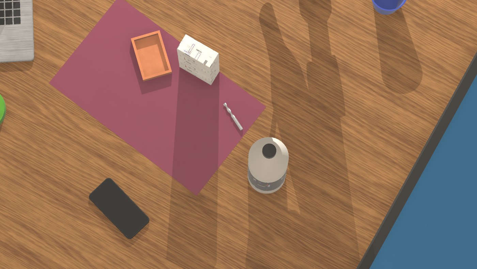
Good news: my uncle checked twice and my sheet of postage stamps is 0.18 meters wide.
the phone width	0.07 meters
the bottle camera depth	3.42 meters
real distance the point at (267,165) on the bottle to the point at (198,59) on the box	0.31 meters
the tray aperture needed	0.07 meters
